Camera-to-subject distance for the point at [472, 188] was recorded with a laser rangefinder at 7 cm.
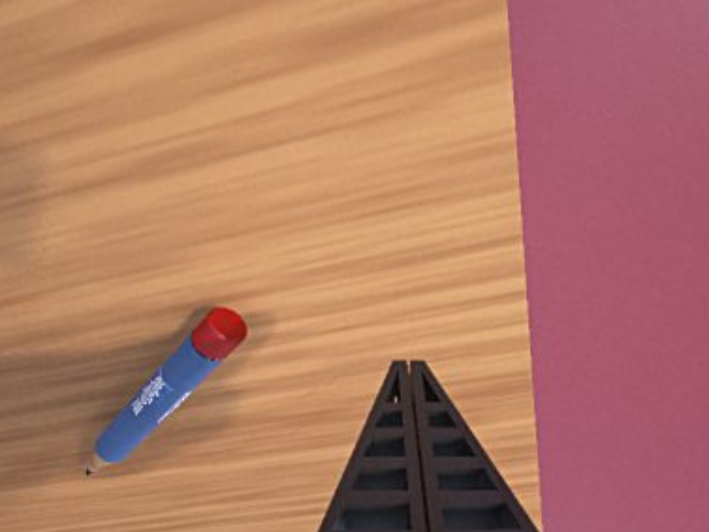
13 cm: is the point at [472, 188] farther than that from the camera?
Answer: No
